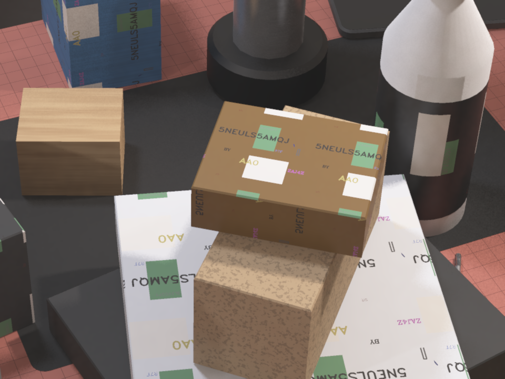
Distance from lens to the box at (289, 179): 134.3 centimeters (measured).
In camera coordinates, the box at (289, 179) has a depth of 134.3 centimeters.
